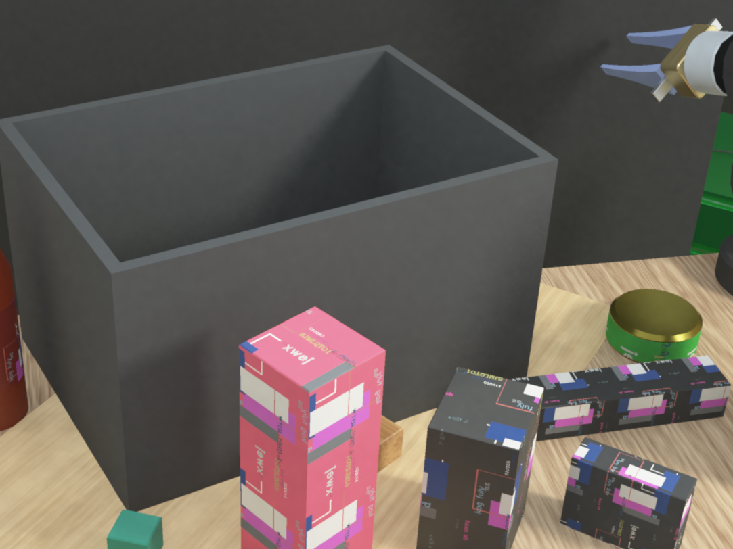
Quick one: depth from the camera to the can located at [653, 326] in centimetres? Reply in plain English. The camera sees the can located at [653, 326] at a depth of 115.6 centimetres.
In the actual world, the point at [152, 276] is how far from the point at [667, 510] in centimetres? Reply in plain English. The segment joining the point at [152, 276] and the point at [667, 510] has a length of 40.8 centimetres.
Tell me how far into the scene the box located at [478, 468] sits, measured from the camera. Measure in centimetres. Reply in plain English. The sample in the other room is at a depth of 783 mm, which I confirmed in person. Measured from the camera, the box located at [478, 468] is 88.8 centimetres away.
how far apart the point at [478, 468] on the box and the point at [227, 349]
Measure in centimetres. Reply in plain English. Taking depth into account, the point at [478, 468] on the box and the point at [227, 349] are 20.5 centimetres apart.
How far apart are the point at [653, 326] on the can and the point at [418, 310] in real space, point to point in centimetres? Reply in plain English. A straight line from the point at [653, 326] on the can to the point at [418, 310] would be 25.6 centimetres long.
